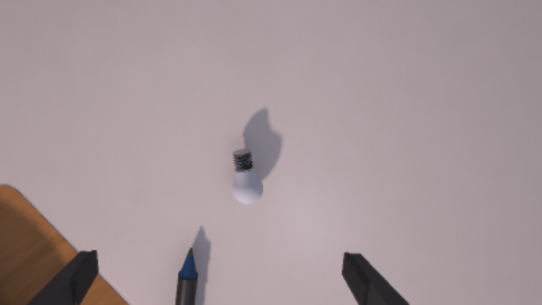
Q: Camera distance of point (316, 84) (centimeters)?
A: 22.3 centimeters.
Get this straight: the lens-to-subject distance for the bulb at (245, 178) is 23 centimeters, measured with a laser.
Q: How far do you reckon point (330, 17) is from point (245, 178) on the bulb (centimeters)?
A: 11.5 centimeters.
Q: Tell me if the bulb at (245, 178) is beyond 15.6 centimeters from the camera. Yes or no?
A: Yes.
